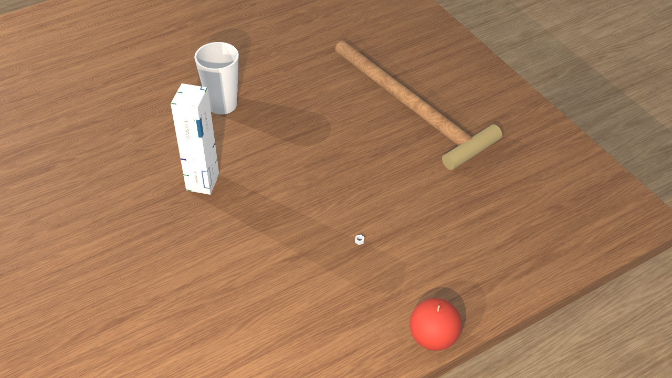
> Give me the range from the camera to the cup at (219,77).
1.37 m
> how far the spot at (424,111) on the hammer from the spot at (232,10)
0.46 m
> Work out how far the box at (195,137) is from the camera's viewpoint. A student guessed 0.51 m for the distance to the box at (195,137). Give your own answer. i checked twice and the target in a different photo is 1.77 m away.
1.23 m
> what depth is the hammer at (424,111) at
1.41 m
